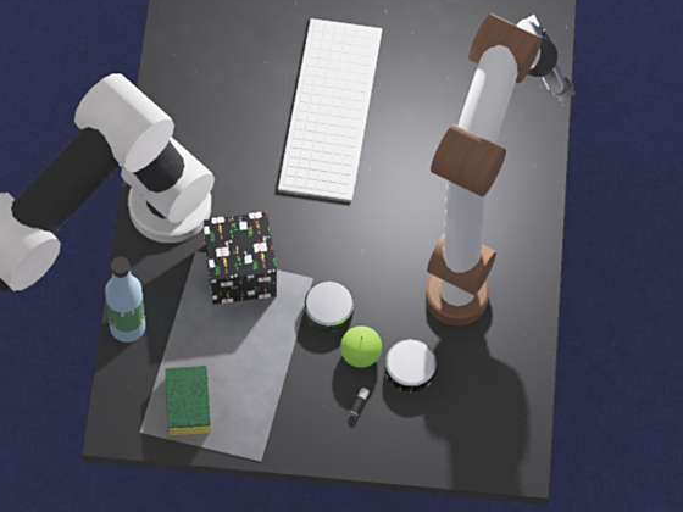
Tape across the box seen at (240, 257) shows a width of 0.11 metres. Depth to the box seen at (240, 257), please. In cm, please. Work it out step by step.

Physical size = 11.0 cm (your figure)
Edges: (207, 262), (274, 253)
Apparent size = √((274 - 207)² + (262 - 253)²) = 68 px
Focal length ≈ 2550 px
Distance from the camera = focal length × physical size / apparent size = 2550 × 11.0 / 68 = 412.5 cm
